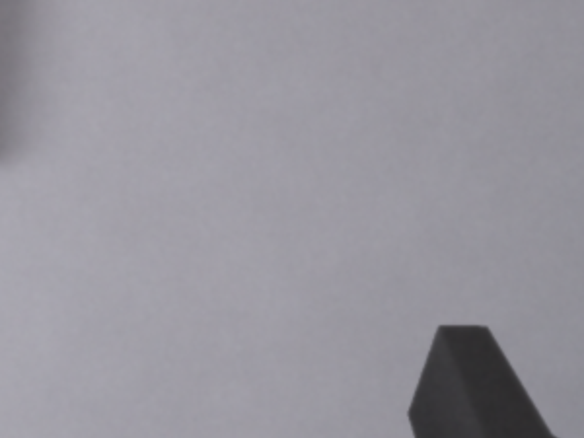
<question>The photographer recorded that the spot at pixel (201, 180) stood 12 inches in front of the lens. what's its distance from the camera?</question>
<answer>12 inches</answer>
